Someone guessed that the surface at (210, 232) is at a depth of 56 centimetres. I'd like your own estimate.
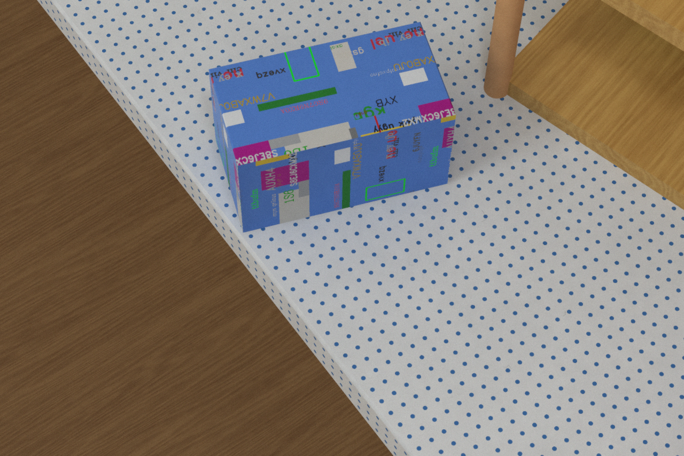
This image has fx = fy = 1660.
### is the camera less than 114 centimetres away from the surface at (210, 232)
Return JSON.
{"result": false}

